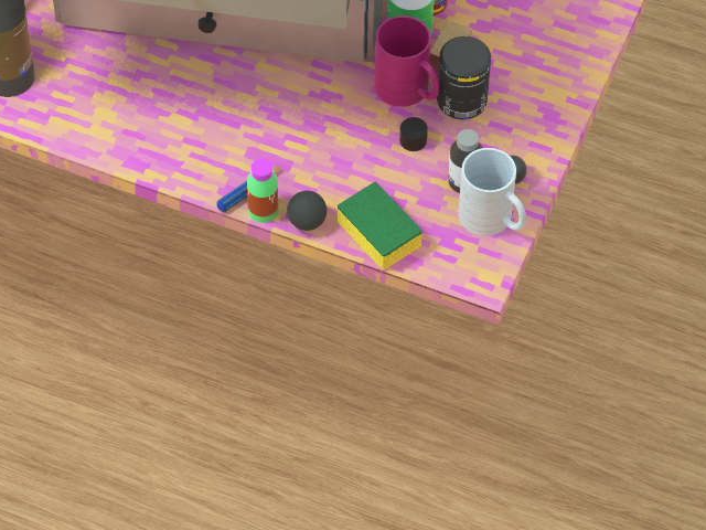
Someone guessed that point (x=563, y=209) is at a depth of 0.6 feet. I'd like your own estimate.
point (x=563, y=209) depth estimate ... 15 feet
